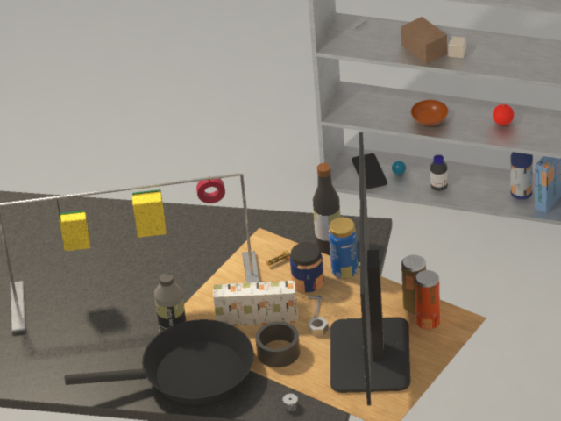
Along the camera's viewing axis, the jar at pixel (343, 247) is 4.81 m out.
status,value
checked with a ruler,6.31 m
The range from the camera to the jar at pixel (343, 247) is 6.31 m.
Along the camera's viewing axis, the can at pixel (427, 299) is 6.13 m out.
